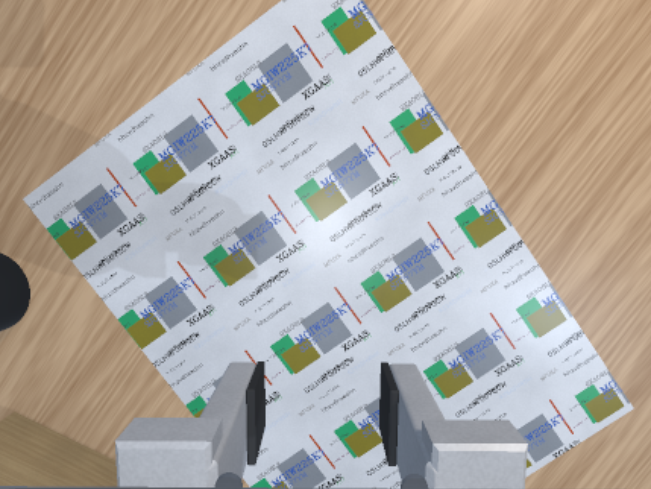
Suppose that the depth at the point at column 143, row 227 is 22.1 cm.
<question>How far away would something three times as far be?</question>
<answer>66.3 cm</answer>
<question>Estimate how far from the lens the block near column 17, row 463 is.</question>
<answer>~20.3 cm</answer>
